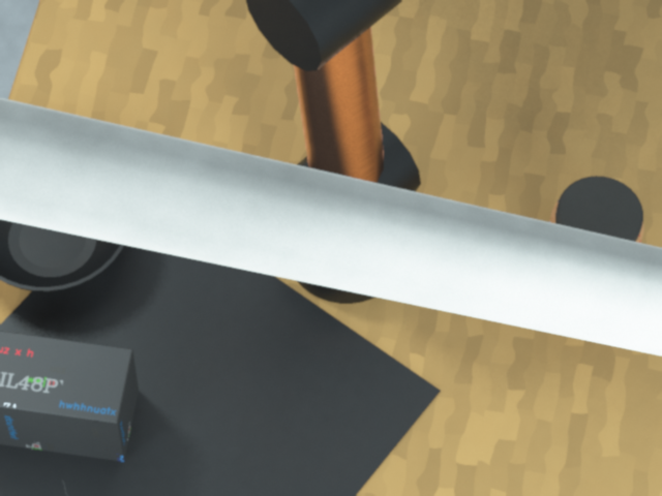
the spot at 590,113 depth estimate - 176 cm
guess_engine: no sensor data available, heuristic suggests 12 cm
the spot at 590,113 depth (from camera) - 176 cm
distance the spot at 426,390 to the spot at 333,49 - 35 cm
